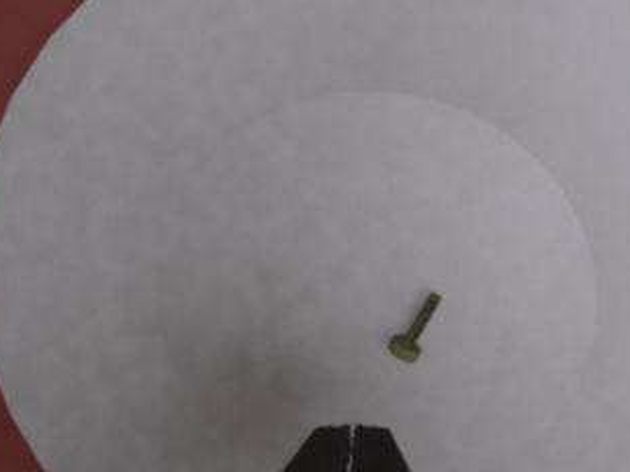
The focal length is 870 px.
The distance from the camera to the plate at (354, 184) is 10 inches.
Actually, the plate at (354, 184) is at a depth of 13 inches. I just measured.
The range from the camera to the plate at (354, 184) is 13 inches.
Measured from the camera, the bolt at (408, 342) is 13 inches away.
